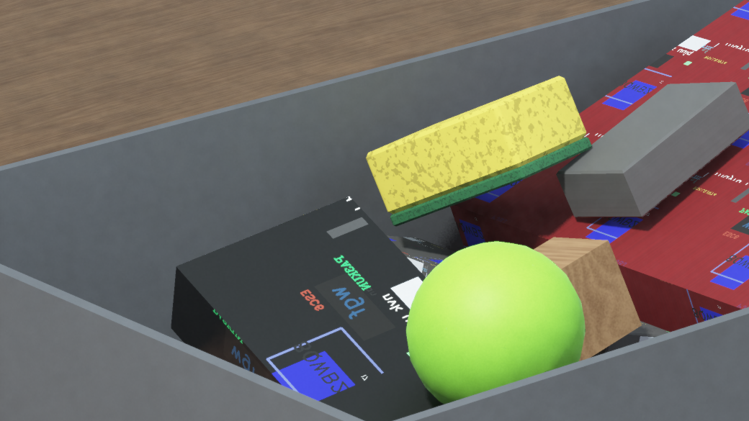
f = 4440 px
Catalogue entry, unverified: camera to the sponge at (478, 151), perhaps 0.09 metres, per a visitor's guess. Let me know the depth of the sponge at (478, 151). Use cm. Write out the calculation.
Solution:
Physical span ~ 3.9 cm
Opposite edges: (463, 113), (493, 190)
Span in pixels = sqrt((493 - 463)**2 + (190 - 113)**2) = 83 px
Depth = focal length * physical span / span in pixels = 4440 * 3.9 / 83 = 208.6 cm
